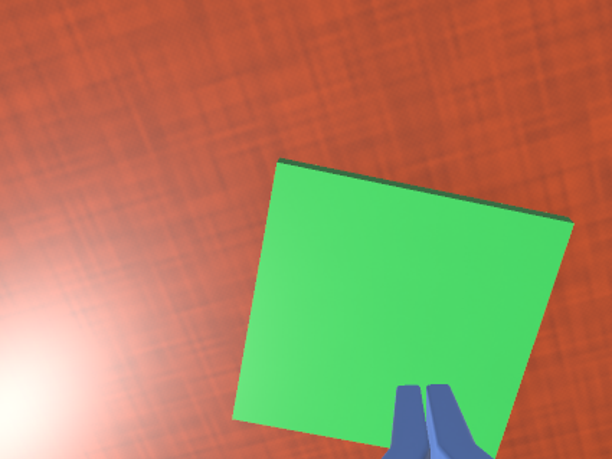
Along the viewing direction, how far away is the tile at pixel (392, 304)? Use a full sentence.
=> Along the camera's viewing axis, the tile at pixel (392, 304) is 0.166 m out.
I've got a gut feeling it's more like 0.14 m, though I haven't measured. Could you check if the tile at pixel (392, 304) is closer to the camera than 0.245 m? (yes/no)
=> Yes
